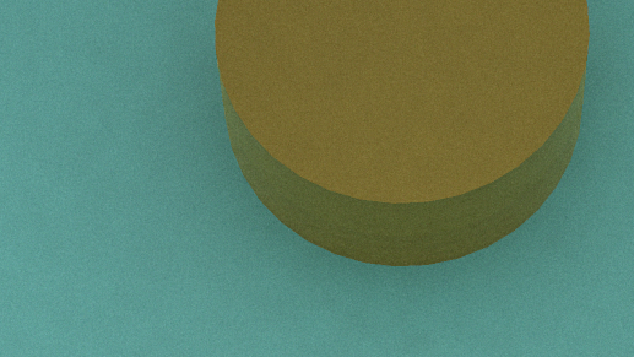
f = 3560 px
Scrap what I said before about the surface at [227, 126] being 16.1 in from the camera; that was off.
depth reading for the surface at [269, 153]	15.9 in
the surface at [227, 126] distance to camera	16.8 in
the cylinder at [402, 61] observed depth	16.1 in
